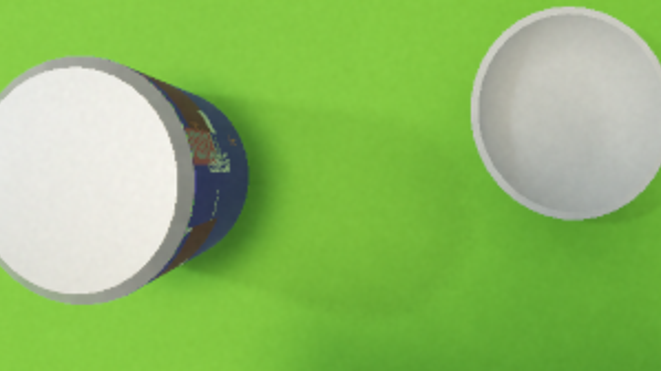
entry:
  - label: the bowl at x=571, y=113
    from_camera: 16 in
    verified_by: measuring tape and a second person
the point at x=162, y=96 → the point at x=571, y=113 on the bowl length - 9.6 in
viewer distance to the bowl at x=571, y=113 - 16 in
